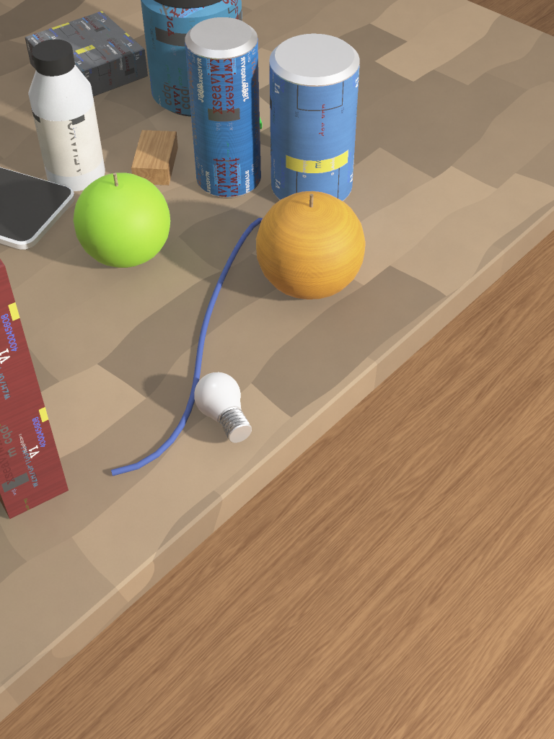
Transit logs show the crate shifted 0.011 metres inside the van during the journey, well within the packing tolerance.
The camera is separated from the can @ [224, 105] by 0.753 metres.
